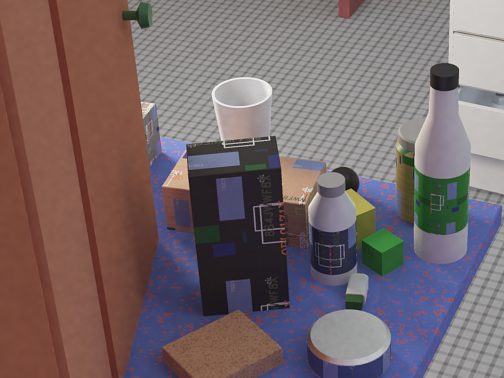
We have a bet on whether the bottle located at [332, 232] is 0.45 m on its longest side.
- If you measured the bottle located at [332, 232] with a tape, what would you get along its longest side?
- 0.13 m
